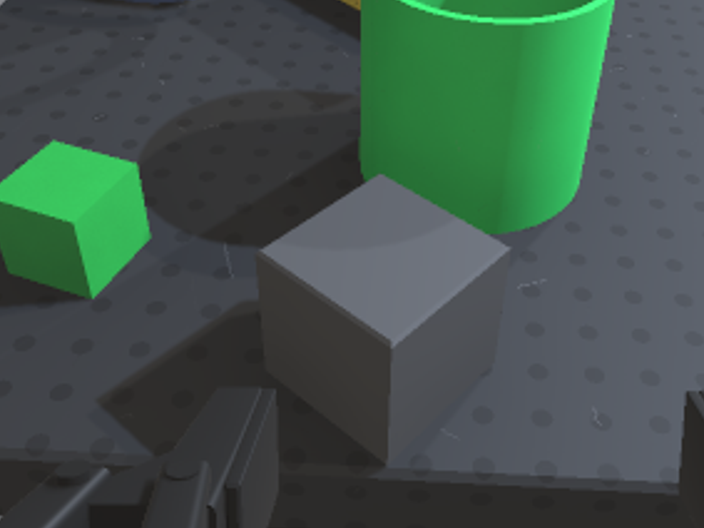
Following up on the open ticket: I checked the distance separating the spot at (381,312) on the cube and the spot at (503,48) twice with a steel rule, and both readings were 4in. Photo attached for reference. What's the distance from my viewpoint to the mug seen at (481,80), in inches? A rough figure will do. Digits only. 11
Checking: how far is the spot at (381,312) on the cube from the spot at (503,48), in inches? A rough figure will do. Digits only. 4
